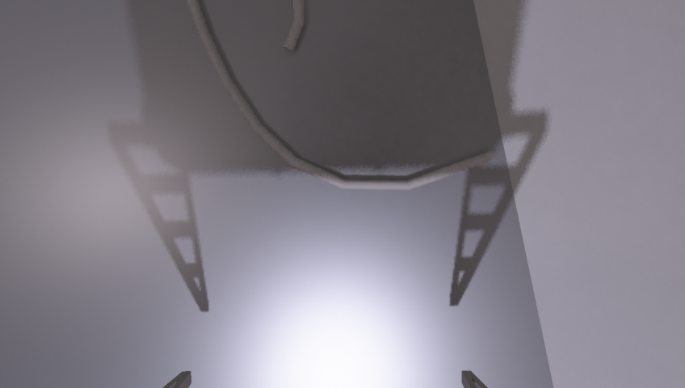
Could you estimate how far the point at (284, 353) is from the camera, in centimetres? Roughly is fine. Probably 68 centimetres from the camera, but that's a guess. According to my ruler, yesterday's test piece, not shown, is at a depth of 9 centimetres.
Around 18 centimetres.

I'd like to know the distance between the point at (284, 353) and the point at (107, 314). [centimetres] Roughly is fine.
Roughly 8 centimetres.

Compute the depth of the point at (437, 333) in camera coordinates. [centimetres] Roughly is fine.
About 18 centimetres from the camera.

